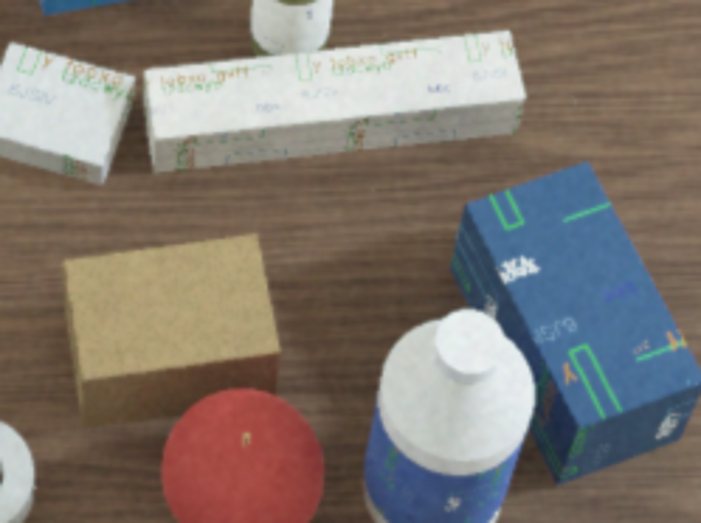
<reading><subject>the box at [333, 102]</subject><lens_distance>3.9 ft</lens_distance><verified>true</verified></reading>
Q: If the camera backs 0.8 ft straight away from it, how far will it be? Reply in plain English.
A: That would be 4.7 ft.
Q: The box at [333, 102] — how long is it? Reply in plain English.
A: 0.5 ft end to end.
